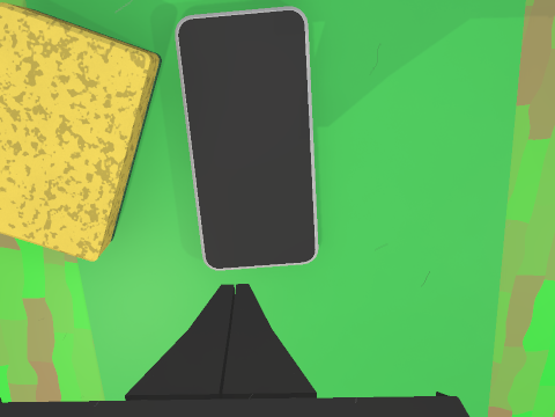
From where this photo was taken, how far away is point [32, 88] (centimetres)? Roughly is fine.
22 centimeters.
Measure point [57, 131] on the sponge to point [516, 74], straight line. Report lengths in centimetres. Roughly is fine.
24 centimeters.
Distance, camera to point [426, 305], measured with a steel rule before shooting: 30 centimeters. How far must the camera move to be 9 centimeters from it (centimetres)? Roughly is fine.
21 centimeters.
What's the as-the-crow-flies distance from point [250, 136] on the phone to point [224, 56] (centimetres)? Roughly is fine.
4 centimeters.
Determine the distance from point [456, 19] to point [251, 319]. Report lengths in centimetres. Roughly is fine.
19 centimeters.
